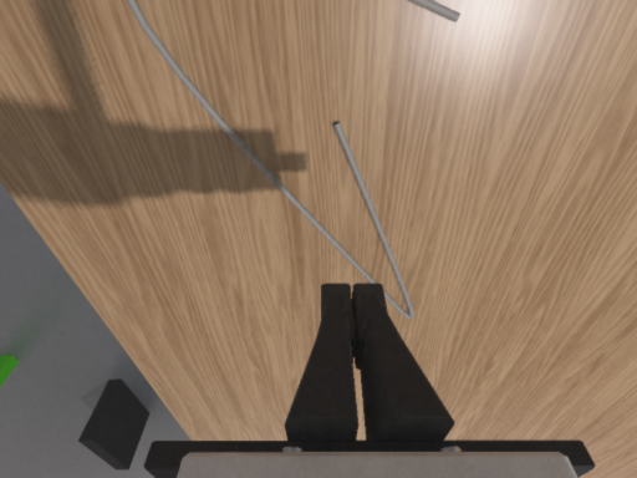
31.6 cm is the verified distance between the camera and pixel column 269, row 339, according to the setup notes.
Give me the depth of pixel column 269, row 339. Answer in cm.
31.6 cm
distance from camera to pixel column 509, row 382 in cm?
37.4 cm
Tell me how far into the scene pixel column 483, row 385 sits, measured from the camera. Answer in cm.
37.7 cm
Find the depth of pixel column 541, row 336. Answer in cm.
31.6 cm
